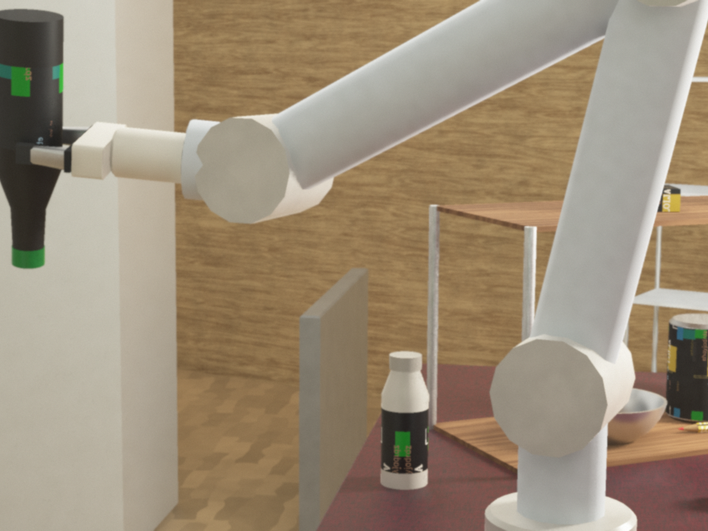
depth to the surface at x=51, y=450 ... 301.9 cm
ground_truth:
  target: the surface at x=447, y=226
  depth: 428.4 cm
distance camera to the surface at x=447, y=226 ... 428.4 cm
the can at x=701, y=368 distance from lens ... 154.8 cm
